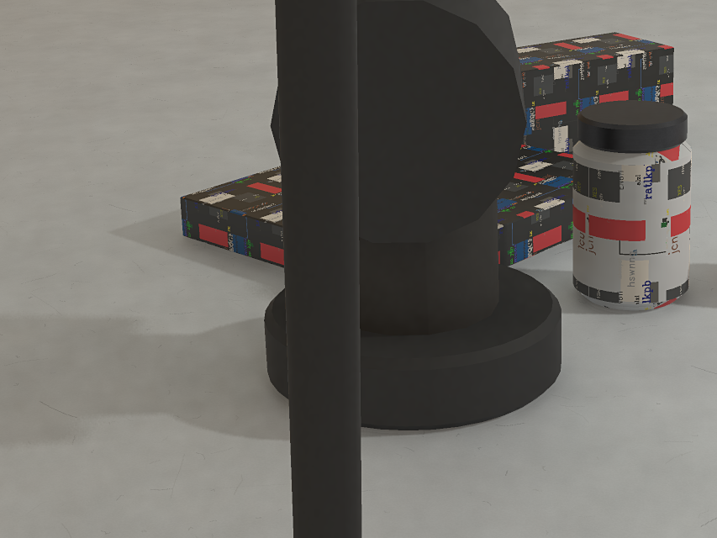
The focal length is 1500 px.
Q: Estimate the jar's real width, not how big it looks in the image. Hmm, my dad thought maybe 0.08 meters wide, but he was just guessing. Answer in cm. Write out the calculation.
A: Distance from the camera ≈ 79.0 cm
Edge pixels: (572, 205), (690, 205)
Size in pixels = 690 - 572 = 118 px
Real size = distance from the camera × size in pixels / focal length = 79.0 × 118 / 1500 = 6.2 cm
